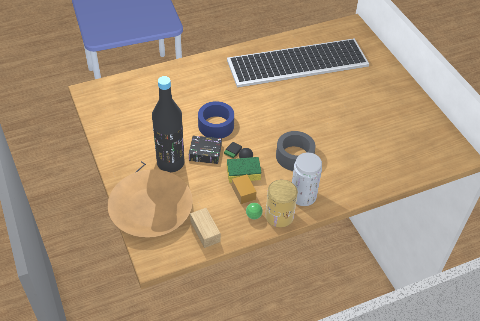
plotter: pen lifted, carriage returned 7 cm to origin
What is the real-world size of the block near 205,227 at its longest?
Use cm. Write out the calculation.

Distance ≈ 162.2 cm
Opposite edges: (196, 210), (214, 244)
Apparent span = sqrt((214 - 196)^2 + (244 - 210)^2) = 38 px
Focal length ≈ 650 px
True span = distance * apparent span / focal length = 162.2 * 38 / 650 = 9.5 cm
